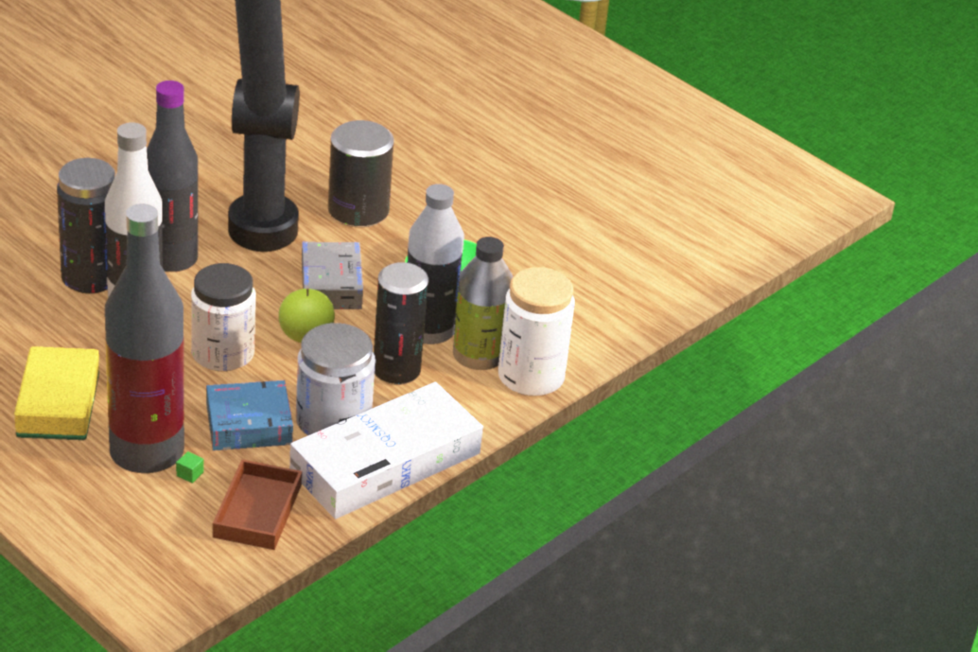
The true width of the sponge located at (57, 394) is 0.08 m.
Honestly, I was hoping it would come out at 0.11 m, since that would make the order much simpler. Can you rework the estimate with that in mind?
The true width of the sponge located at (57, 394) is 0.08 m.
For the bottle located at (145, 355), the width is 0.07 m.
